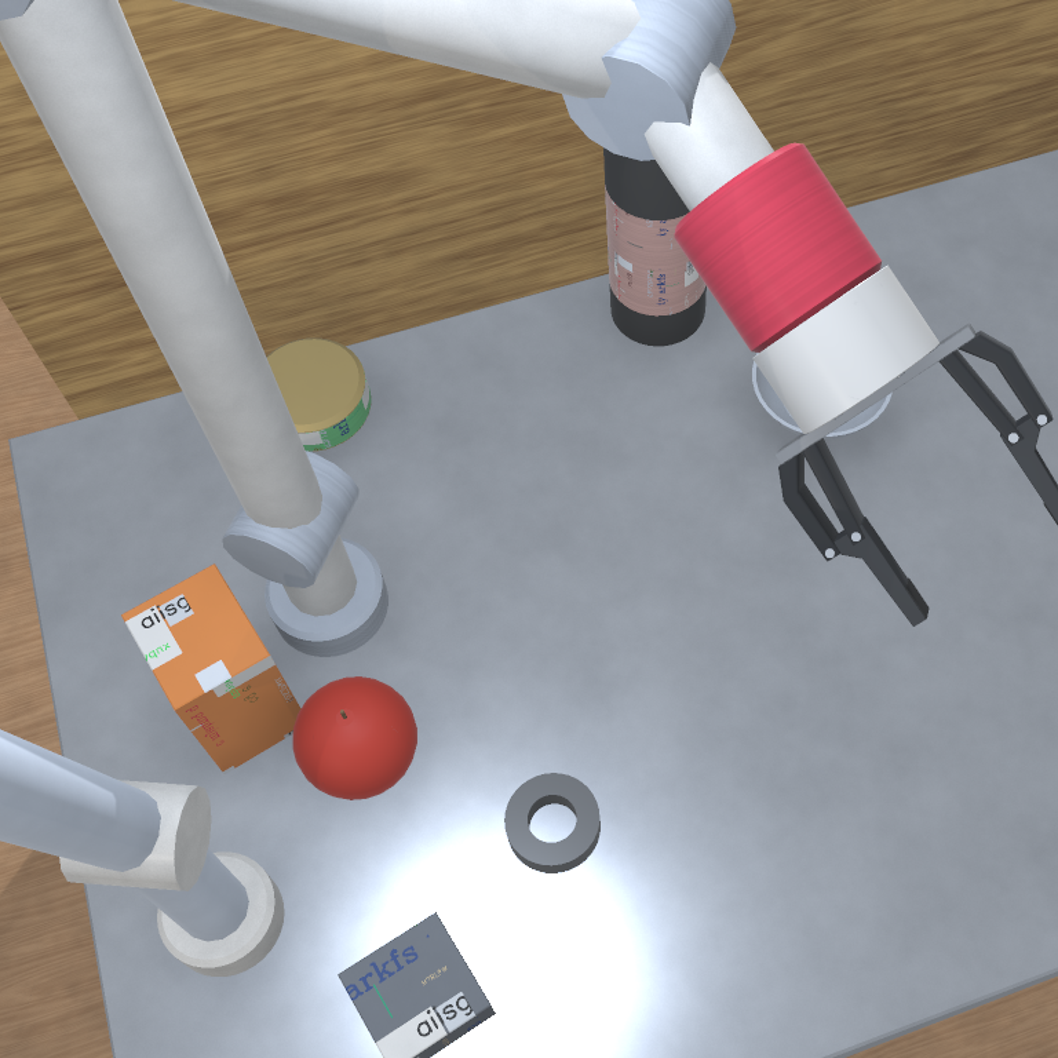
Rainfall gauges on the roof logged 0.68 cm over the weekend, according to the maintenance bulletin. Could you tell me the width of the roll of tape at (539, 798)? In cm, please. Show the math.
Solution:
Depth ≈ 95.6 cm
Edges: (504, 823), (599, 823)
Apparent span = 599 - 504 = 95 px
Focal length ≈ 1470 px
Physical span = depth × apparent span / focal length = 95.6 × 95 / 1470 = 6.2 cm
